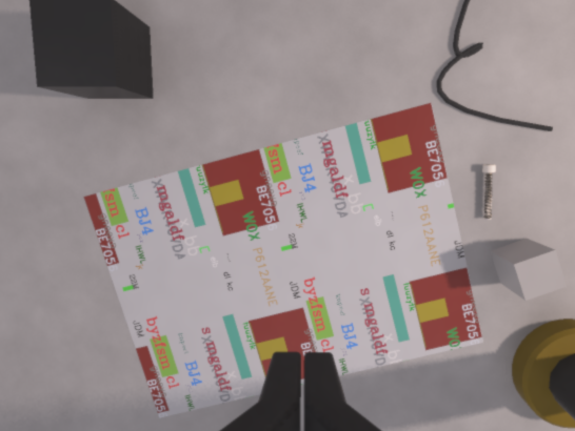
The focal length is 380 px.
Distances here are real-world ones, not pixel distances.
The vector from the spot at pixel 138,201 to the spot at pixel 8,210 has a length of 11 centimetres.
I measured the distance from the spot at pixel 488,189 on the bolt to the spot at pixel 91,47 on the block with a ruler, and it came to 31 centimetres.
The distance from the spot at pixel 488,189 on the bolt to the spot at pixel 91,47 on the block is 31 centimetres.
